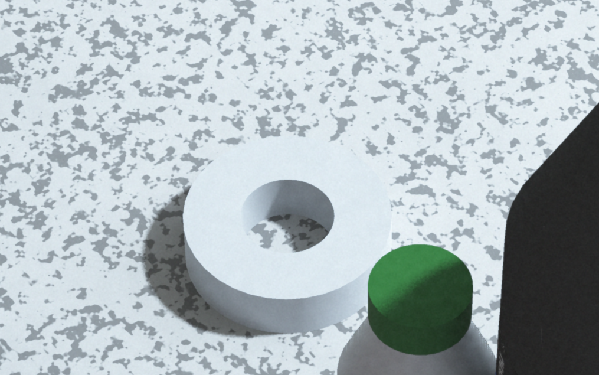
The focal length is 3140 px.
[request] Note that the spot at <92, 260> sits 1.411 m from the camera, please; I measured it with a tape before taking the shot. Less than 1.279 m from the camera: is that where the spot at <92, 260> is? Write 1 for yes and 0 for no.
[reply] 0
